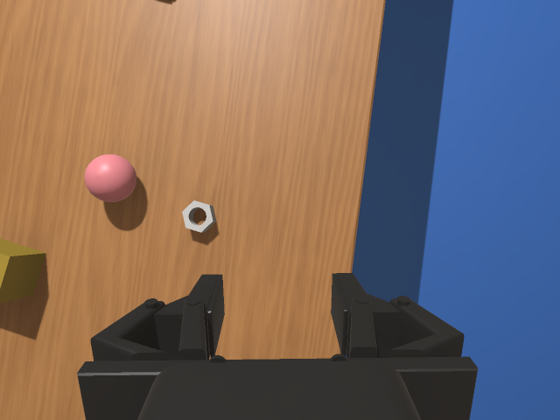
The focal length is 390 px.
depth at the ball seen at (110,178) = 32.8 centimetres
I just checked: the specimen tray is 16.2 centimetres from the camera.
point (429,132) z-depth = 108.8 centimetres
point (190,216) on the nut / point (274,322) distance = 12.3 centimetres
